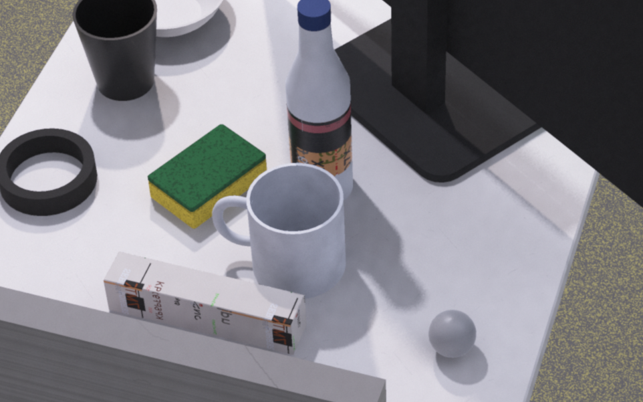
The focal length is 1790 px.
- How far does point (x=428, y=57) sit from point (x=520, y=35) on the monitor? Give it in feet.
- 0.4 feet.
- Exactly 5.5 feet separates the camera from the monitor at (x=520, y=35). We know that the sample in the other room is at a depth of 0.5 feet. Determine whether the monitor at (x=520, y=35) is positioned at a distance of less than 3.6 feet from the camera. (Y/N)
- N.
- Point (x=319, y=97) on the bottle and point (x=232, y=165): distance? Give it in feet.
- 0.5 feet.
